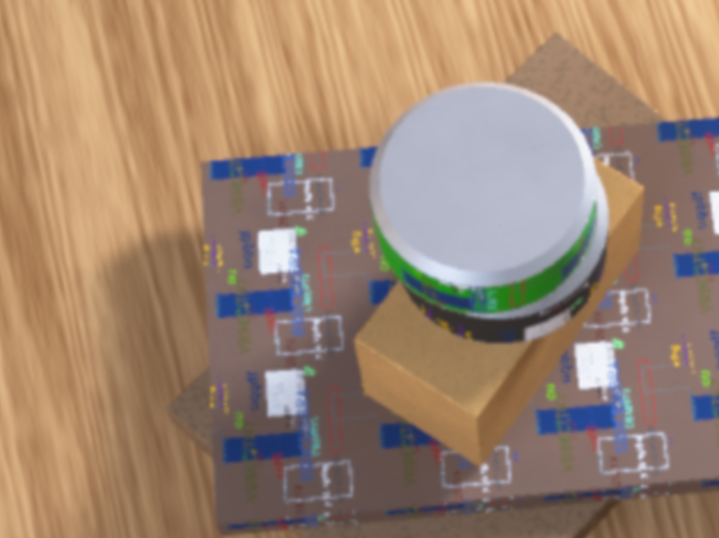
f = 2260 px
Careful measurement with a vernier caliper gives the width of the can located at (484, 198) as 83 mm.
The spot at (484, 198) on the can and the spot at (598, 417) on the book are 146 mm apart.
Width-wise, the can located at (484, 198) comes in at 83 mm.
